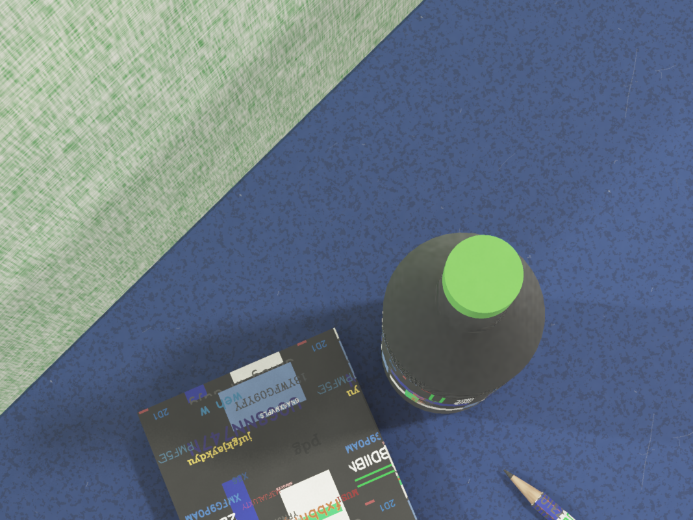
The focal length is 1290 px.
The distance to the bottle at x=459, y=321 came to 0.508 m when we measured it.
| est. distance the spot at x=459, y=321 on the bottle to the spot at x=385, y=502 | 0.243 m. |
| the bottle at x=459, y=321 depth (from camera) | 0.508 m. |
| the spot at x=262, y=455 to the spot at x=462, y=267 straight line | 0.292 m. |
